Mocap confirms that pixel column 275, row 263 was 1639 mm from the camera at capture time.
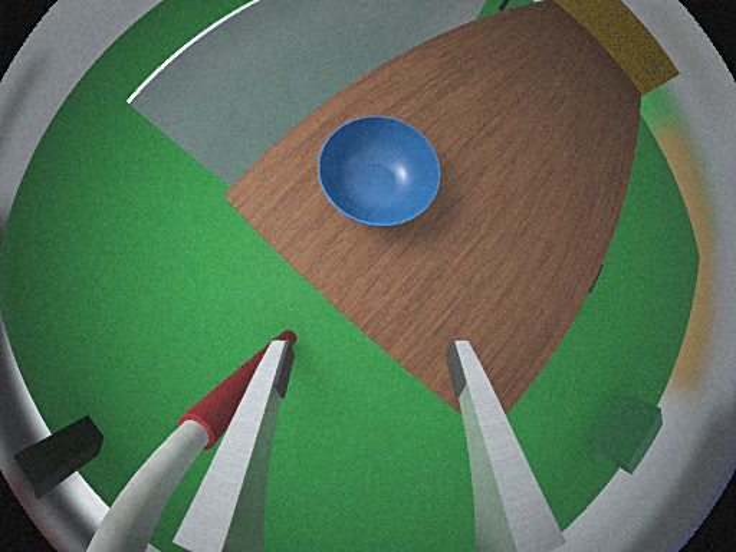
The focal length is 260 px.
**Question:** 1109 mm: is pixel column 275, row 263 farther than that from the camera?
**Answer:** Yes.

